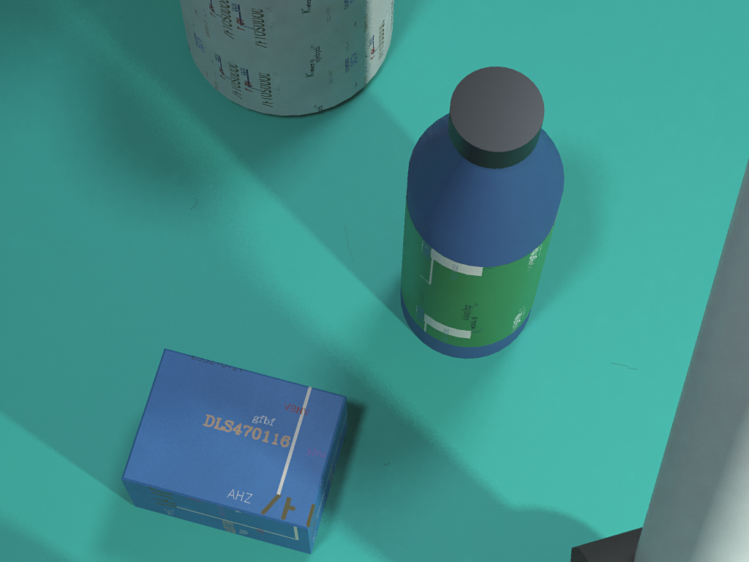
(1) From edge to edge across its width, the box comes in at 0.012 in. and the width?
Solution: 0.012 in can't be right. It looks like about 3 in.
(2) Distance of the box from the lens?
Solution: Around 25.8 in.
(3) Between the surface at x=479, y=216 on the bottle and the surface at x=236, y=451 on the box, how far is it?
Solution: Around 5.4 in.
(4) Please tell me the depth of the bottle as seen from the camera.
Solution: Around 23.3 in.
